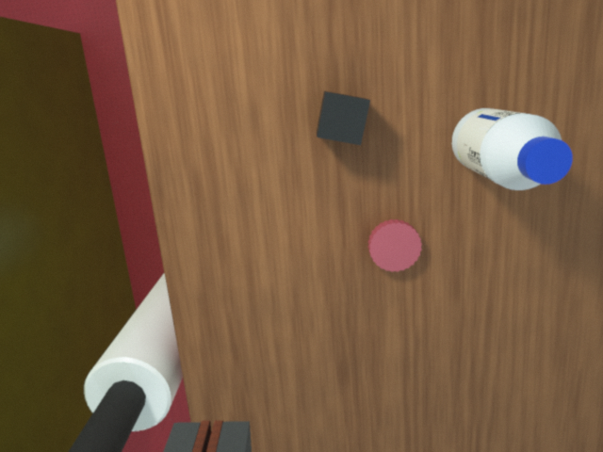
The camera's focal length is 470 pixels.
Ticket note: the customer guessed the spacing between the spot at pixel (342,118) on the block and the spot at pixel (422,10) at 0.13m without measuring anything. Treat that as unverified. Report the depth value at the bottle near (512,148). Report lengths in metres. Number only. 0.323
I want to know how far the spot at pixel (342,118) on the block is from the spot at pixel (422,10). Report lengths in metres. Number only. 0.114
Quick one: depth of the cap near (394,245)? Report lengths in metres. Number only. 0.439
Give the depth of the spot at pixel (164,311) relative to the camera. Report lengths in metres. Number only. 0.571
